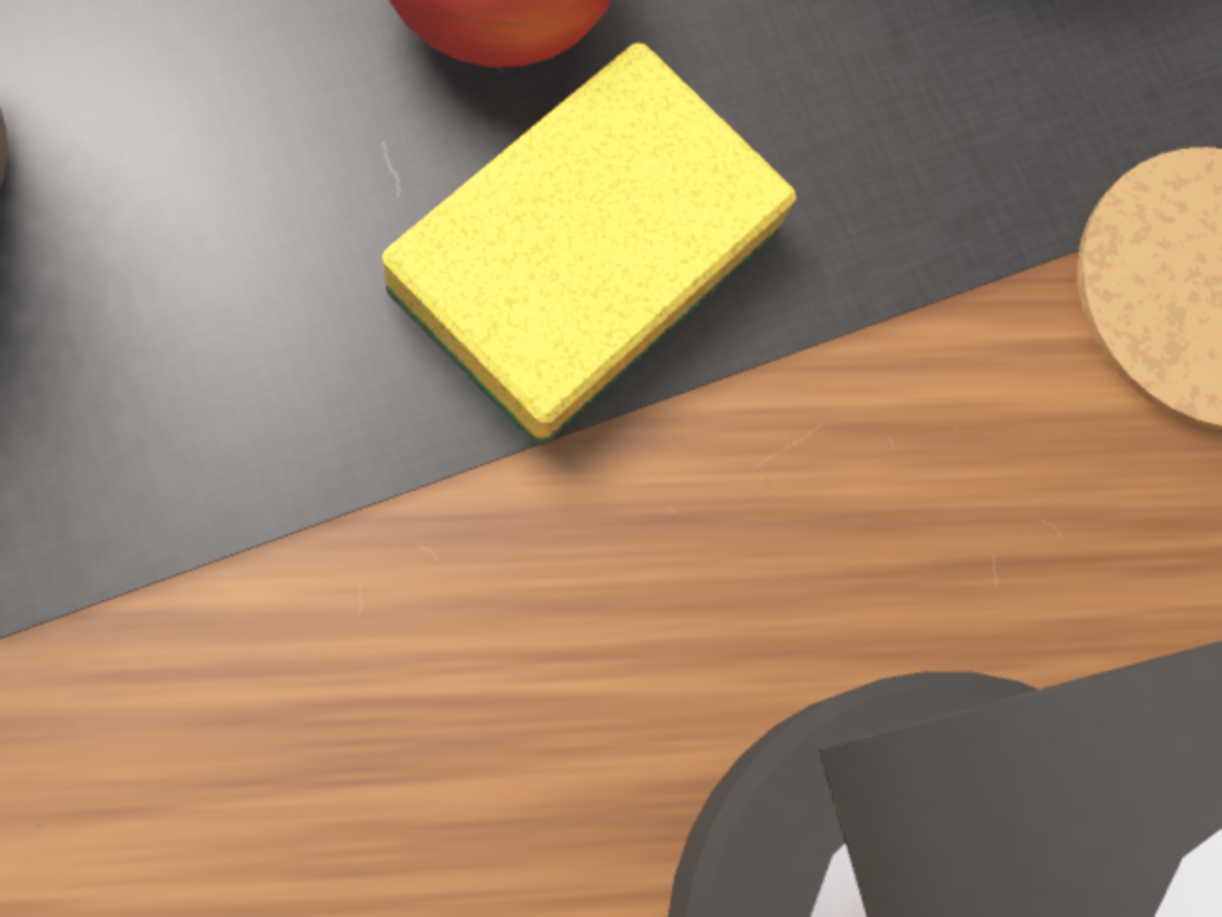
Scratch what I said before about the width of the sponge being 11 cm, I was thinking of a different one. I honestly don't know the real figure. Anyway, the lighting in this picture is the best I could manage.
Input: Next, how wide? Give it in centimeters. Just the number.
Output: 6.3
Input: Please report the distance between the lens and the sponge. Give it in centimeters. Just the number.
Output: 37.4
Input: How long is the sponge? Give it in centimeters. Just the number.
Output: 9.5
